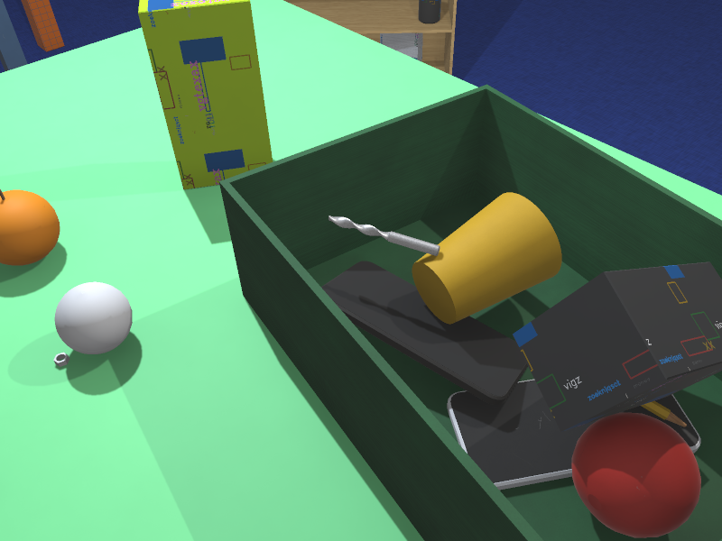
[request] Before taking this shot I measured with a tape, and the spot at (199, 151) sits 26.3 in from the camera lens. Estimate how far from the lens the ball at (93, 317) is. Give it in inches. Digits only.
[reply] 19.5
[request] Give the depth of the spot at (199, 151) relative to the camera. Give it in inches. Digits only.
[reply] 26.3
